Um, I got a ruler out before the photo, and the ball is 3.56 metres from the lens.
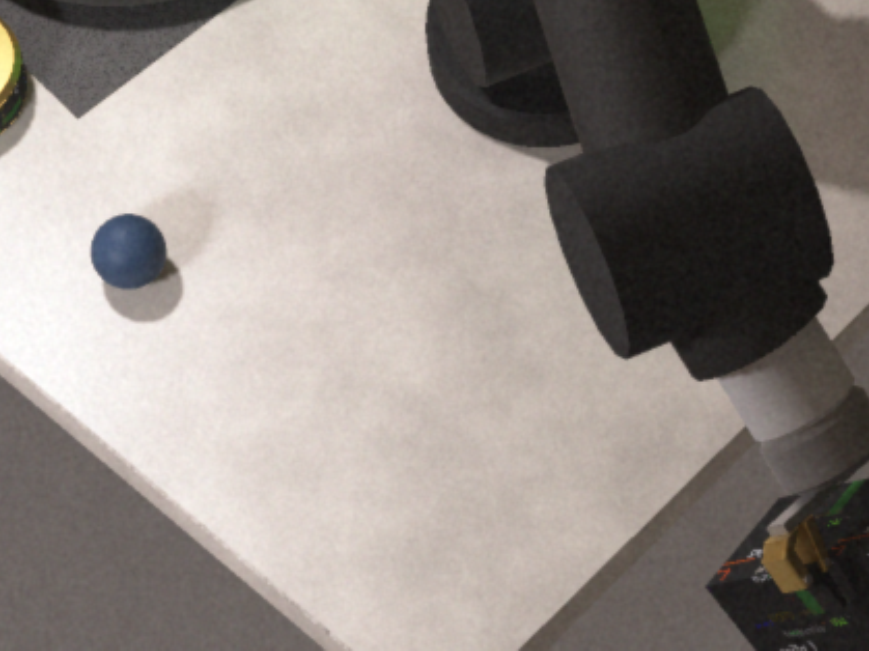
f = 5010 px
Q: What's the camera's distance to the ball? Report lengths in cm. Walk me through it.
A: Depth: about 356.0 cm (your figure)
So the depth is 356.0 cm.
